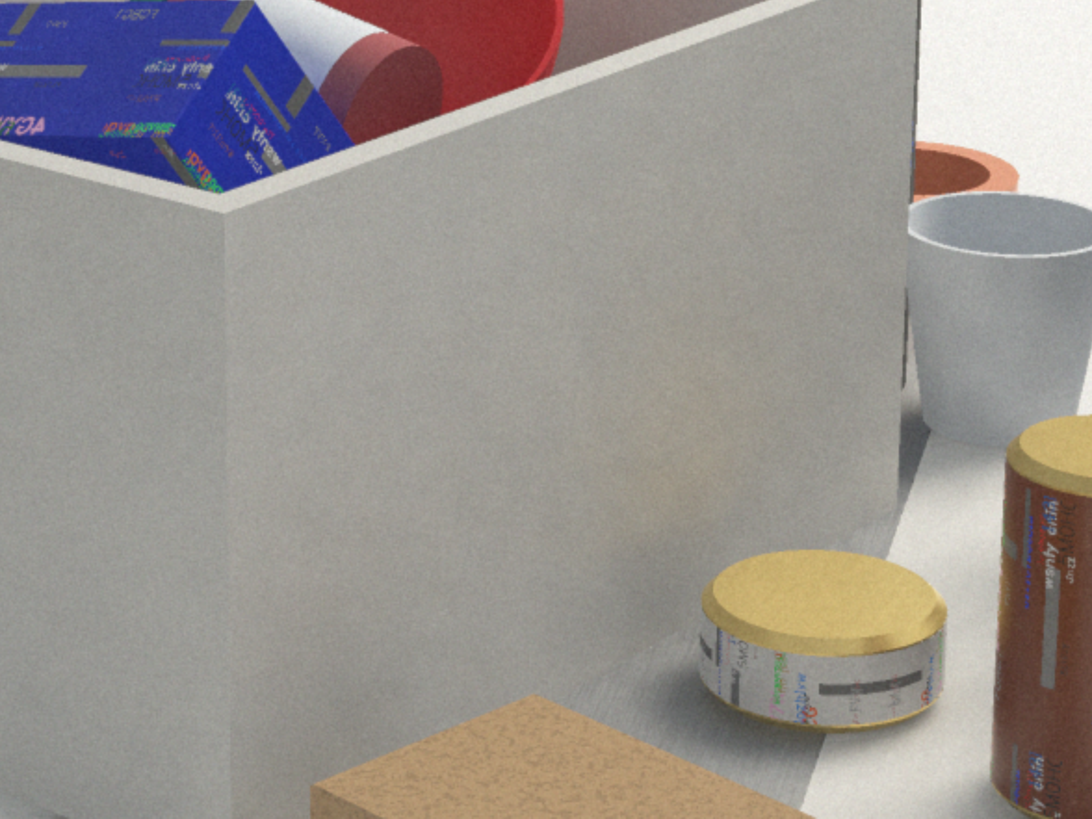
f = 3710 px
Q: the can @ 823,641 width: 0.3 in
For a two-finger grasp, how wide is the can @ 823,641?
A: It looks closer to 0.3 ft, so I'd double-check that 0.3 in.
